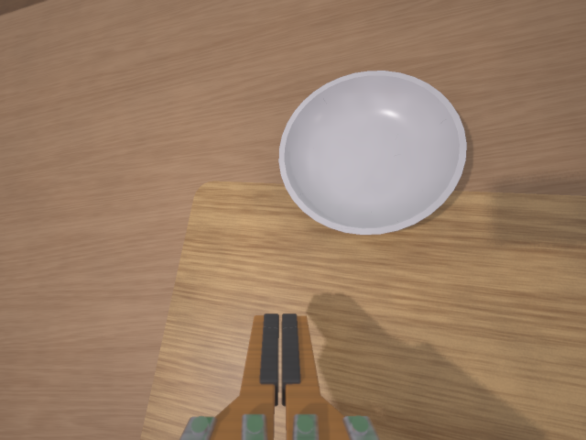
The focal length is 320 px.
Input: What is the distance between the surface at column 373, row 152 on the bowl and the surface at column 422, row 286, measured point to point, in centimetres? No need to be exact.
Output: 8 centimetres
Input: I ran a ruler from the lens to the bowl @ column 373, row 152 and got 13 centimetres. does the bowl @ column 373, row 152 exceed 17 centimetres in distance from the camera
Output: no
